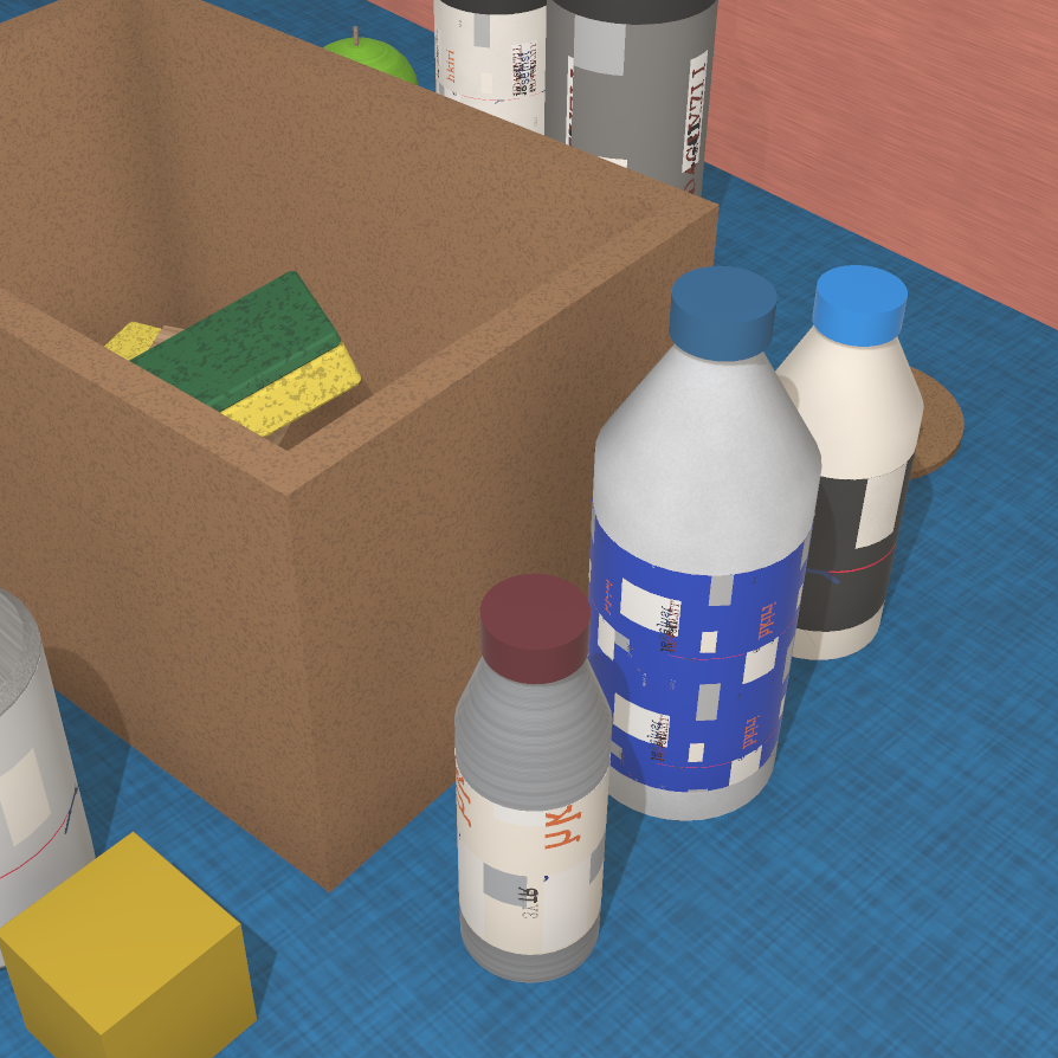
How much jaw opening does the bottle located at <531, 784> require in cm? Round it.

around 4 centimeters

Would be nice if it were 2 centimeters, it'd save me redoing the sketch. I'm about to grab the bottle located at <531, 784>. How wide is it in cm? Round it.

around 4 centimeters

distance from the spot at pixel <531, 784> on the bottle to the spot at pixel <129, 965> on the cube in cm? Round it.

around 13 centimeters

